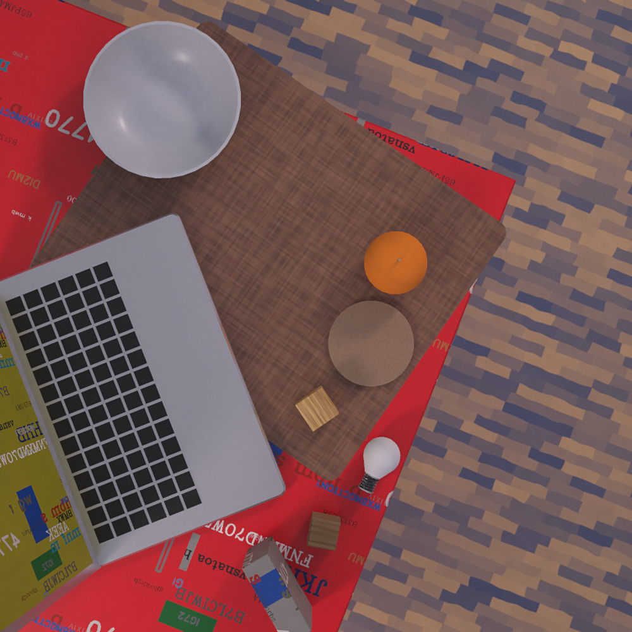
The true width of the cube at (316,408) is 3 cm.
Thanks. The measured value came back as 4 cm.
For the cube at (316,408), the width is 4 cm.
